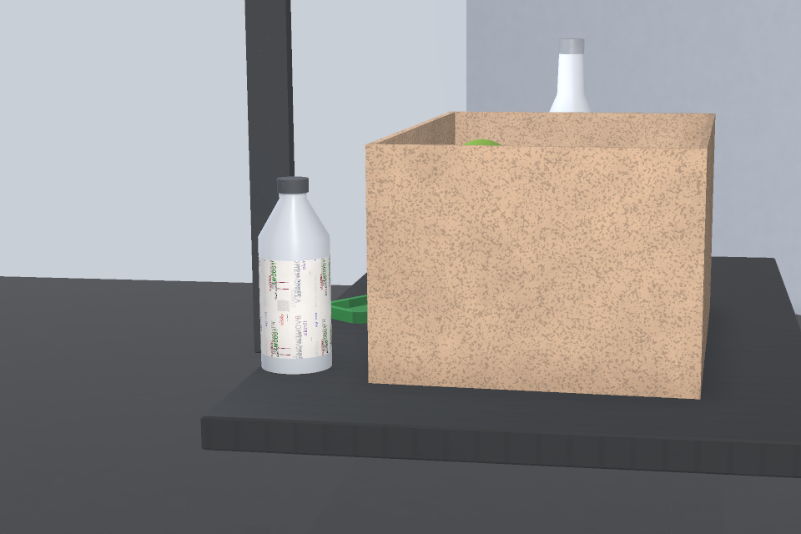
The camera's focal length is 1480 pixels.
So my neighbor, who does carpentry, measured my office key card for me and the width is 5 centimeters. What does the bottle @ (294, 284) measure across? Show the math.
Distance ≈ 139.6 cm
Edge pixels: (258, 275), (329, 274)
Apparent size = sqrt((329 - 258)^2 + (275 - 274)^2) = 71 px
Physical size = distance * apparent size / focal length = 139.6 * 71 / 1480 = 6.7 cm
